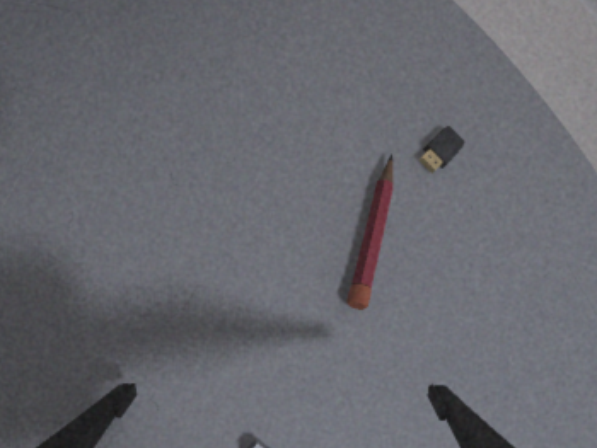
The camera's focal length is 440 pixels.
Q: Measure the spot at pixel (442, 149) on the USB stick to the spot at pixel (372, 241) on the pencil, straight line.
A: about 0.098 m
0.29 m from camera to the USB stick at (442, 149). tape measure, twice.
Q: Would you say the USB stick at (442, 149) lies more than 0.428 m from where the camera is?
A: no
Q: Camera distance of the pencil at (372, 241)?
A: about 0.232 m
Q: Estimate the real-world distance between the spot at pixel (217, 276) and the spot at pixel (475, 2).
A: about 2.597 m
